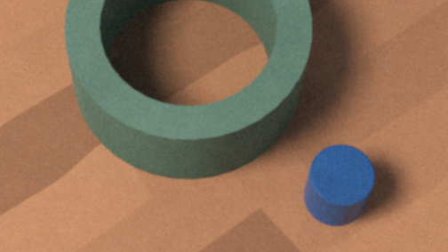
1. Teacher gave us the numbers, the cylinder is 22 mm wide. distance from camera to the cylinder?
about 422 mm
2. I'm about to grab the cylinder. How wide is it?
22 mm
